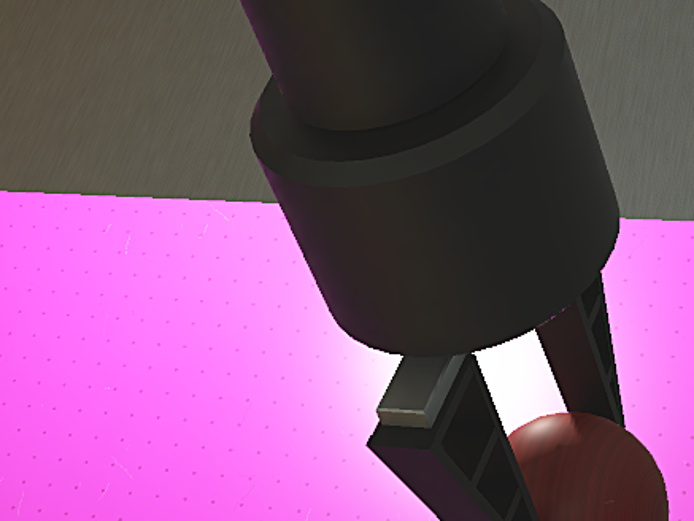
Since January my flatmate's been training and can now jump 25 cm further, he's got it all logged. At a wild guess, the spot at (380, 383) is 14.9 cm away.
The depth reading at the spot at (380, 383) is 92.9 cm.
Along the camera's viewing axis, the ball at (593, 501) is 47.4 cm out.
